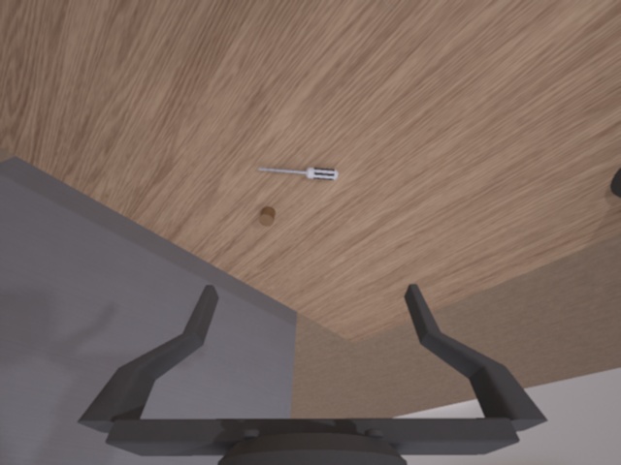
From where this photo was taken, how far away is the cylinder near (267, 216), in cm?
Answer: 36
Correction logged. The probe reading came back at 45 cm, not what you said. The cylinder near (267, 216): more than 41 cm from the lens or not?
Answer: Yes.
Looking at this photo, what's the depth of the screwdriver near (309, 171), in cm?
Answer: 40
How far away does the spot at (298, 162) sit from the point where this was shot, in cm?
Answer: 41
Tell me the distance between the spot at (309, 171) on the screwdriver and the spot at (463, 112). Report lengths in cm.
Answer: 24
